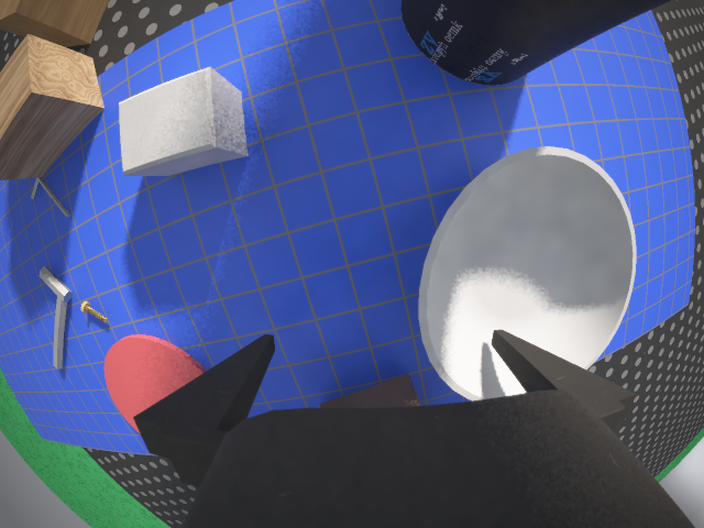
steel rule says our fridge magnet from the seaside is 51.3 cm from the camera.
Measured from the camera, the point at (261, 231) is 12.7 cm away.
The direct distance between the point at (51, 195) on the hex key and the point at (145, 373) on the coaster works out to 12 cm.
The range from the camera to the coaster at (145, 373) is 14.1 cm.
